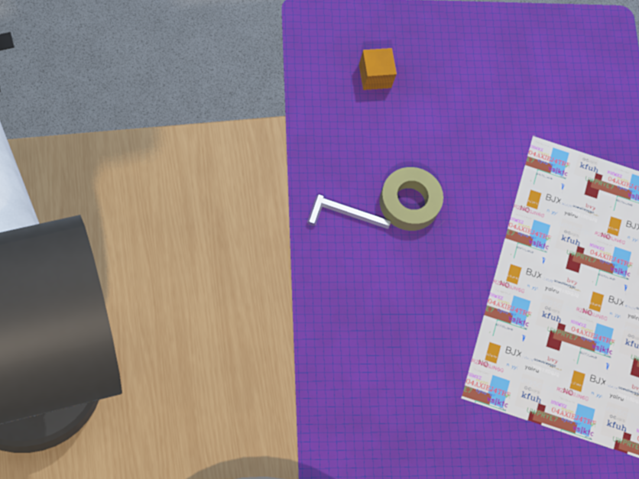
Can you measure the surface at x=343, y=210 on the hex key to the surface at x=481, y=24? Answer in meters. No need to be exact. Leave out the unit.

0.3

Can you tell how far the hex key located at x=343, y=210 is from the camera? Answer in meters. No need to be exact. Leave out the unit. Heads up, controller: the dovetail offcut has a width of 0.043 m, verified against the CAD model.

1.3

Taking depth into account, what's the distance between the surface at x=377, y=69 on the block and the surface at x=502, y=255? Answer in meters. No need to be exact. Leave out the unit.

0.2

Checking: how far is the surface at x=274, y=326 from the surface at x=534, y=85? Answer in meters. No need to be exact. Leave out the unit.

0.4

